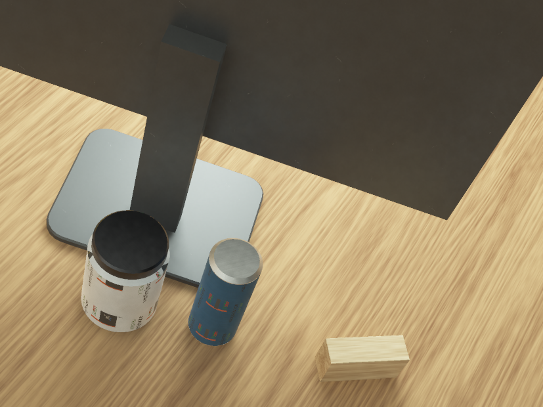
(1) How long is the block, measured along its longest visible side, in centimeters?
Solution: 9.7cm
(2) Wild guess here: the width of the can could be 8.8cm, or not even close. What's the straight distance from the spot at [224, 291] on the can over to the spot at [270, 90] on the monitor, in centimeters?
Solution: 19.5cm
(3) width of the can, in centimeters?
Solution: 5.1cm
